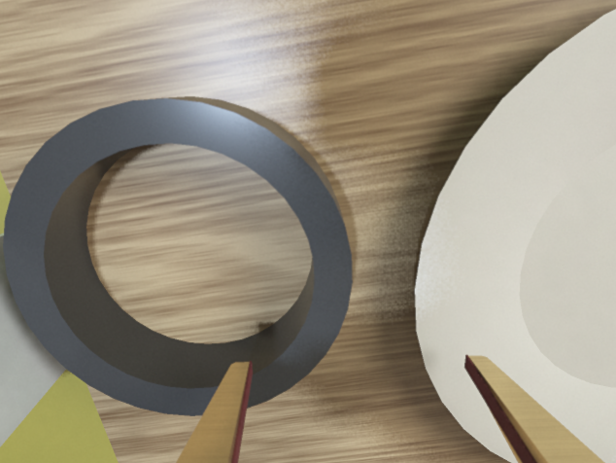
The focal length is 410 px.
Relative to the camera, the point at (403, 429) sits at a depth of 6.6 in.
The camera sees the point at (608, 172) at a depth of 5.1 in.
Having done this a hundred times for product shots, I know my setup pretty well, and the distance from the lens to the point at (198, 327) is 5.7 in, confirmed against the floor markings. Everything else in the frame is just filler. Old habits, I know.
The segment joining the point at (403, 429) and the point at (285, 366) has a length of 2.7 in.
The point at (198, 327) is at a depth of 5.7 in.
